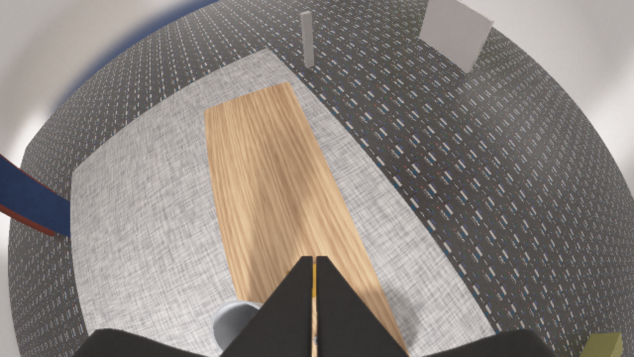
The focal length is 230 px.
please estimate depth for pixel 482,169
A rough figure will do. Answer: That's 54 inches.
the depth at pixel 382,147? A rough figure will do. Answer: I'd estimate 58 inches.
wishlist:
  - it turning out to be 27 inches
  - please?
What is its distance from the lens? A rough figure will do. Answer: 58 inches from the camera.
